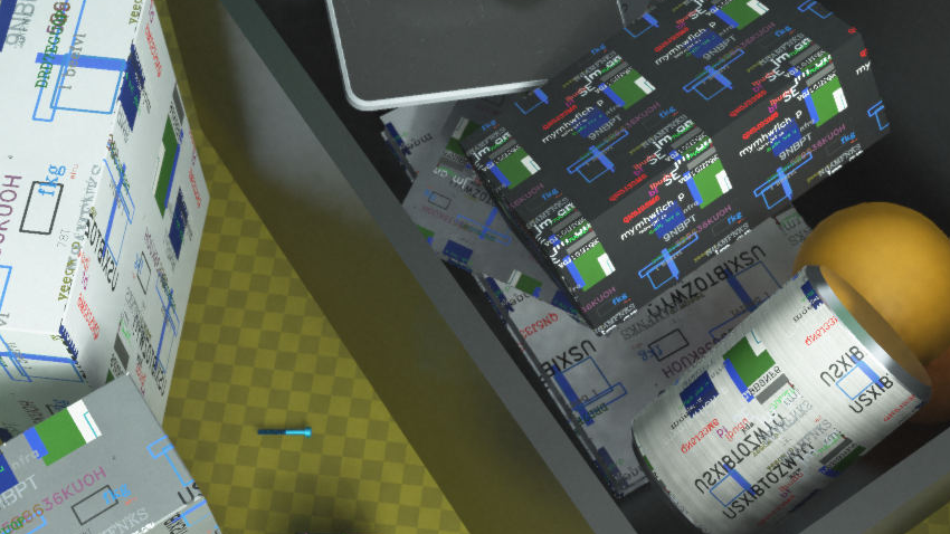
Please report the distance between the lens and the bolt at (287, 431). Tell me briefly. The camera sees the bolt at (287, 431) at a depth of 74.3 centimeters.
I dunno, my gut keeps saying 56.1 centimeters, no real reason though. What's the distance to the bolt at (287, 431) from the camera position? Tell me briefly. The z-distance from the camera to the bolt at (287, 431) is 74.3 centimeters.
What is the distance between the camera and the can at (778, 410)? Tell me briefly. Measured from the camera, the can at (778, 410) is 58 centimeters away.
